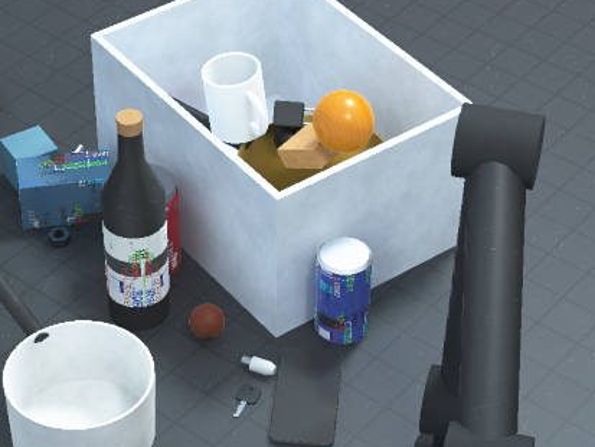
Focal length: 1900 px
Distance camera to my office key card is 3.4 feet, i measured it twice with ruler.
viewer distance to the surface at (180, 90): 8.4 feet.
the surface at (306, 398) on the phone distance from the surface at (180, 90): 1.7 feet.
